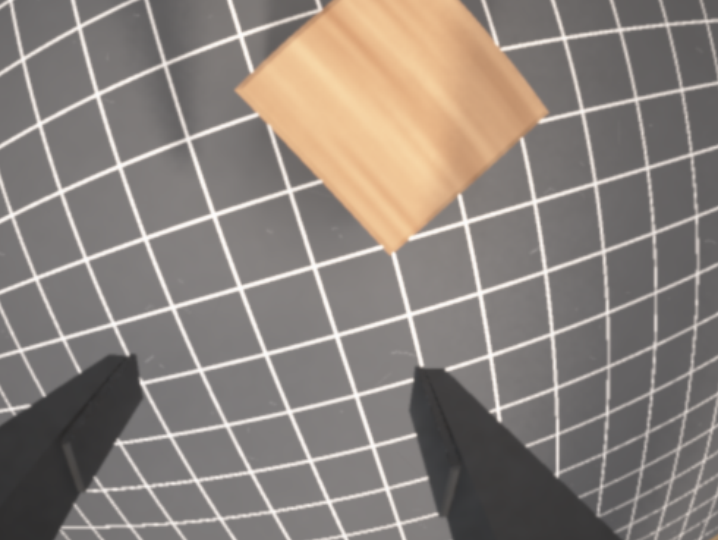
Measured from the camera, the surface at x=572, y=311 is 167 millimeters away.
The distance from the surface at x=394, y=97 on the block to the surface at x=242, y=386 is 122 millimeters.
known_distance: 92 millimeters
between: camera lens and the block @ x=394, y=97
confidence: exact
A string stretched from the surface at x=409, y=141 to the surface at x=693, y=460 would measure 269 millimeters.
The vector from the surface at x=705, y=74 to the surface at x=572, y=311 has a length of 121 millimeters.
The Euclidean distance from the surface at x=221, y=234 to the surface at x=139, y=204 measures 32 millimeters.
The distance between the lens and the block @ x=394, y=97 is 92 millimeters.
